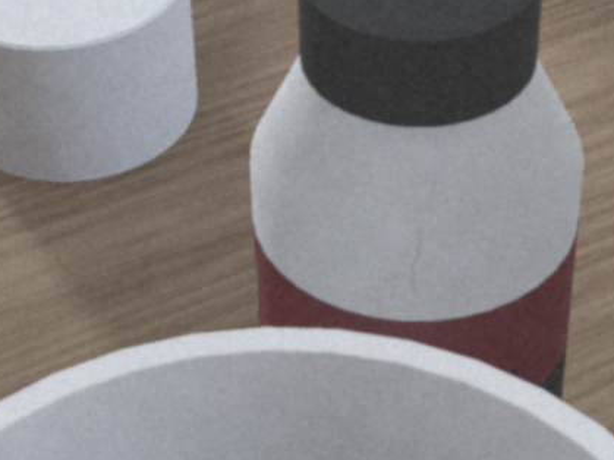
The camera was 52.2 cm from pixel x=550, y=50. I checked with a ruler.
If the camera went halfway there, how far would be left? 26.1 cm.
